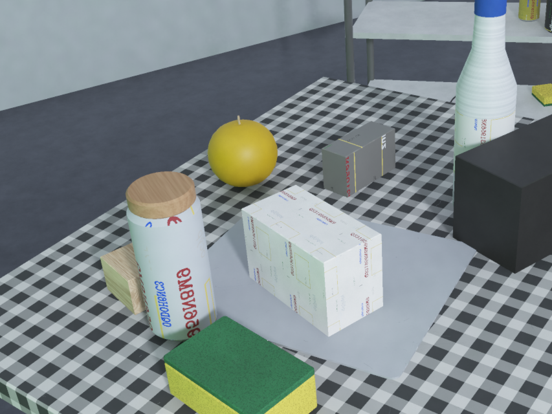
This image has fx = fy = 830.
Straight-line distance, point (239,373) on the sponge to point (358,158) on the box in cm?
~36.1 centimetres
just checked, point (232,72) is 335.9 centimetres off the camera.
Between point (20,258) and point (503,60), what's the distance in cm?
~177.8 centimetres
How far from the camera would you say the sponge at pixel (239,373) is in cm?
~64.3 centimetres
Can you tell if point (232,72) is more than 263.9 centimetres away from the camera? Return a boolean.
true
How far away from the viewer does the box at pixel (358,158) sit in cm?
~93 centimetres
